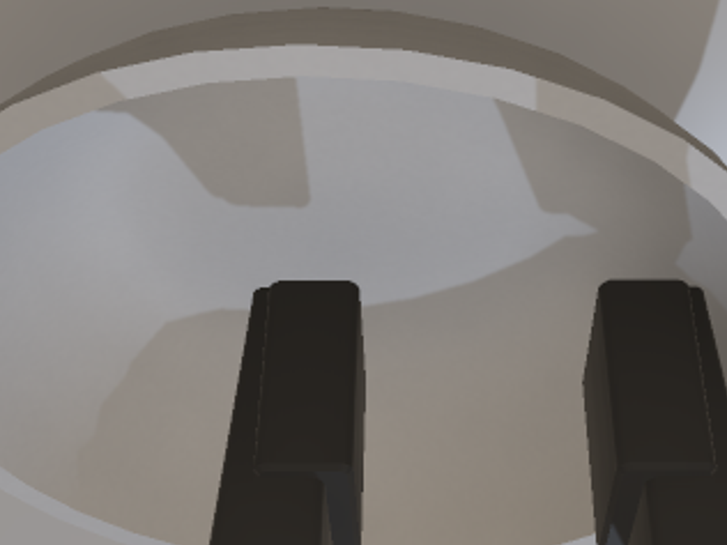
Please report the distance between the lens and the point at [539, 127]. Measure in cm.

around 12 centimeters

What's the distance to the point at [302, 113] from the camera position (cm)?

around 12 centimeters

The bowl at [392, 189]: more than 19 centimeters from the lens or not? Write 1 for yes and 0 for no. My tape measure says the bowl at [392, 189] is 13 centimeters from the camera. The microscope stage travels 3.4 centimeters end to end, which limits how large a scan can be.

0

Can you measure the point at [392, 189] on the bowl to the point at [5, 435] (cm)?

around 5 centimeters

